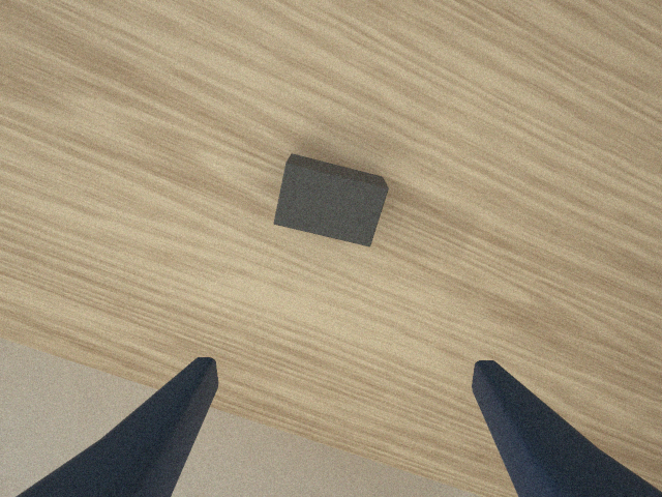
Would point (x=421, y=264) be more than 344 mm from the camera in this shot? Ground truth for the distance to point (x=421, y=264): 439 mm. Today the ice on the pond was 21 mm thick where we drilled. Yes.
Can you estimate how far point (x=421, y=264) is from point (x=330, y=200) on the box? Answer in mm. 147 mm.
